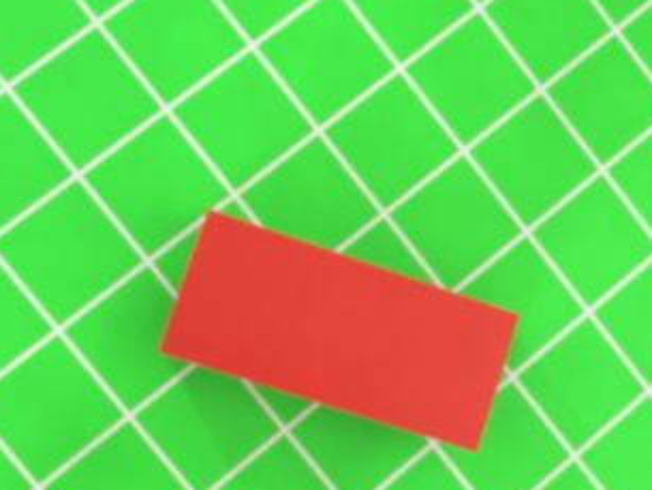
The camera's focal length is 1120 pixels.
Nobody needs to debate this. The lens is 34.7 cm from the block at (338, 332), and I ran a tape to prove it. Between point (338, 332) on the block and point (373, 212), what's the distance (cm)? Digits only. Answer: 5.1
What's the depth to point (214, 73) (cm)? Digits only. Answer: 37.7
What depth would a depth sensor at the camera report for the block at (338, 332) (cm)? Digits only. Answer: 34.7
